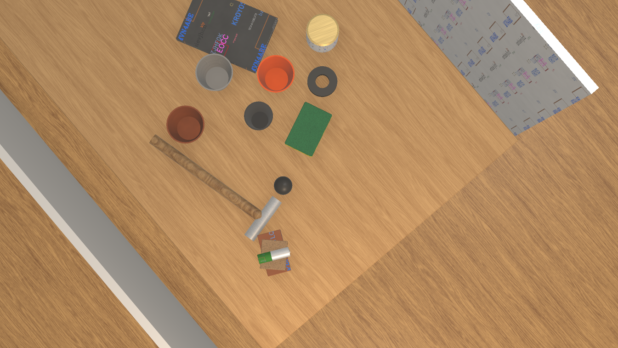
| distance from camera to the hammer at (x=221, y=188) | 332 cm. |
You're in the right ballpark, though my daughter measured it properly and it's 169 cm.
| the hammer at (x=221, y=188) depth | 169 cm. |
